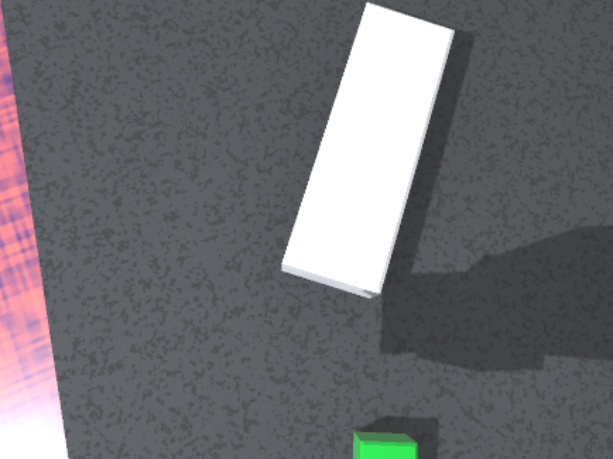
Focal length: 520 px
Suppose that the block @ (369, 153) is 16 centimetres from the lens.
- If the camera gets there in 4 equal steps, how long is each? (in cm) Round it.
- 4 centimetres
